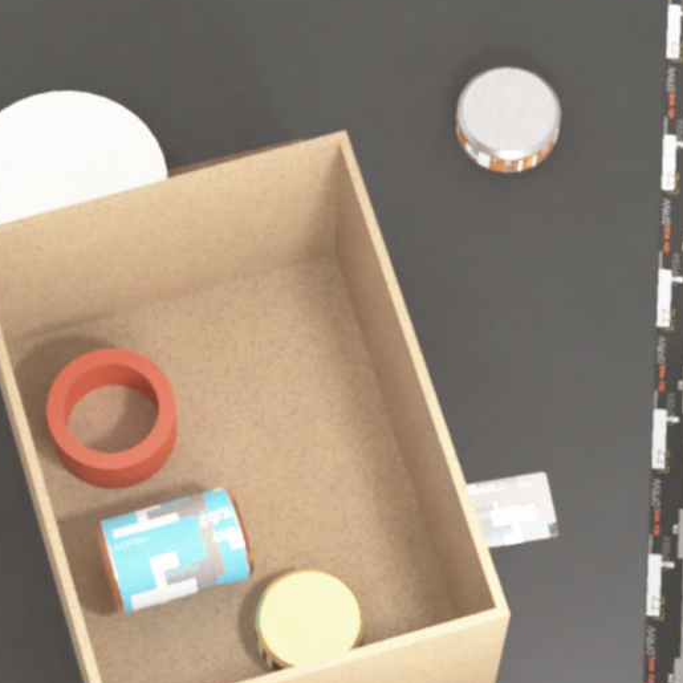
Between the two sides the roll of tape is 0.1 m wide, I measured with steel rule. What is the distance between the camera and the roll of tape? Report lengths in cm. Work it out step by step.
Real size: about 10.0 cm, as given
Edges: (48, 419), (175, 419)
Apparent size = 175 - 48 = 127 px
Focal length: about 3200 px
Depth = focal length * real size / apparent size = 3200 * 10.0 / 127 = 252.0 cm
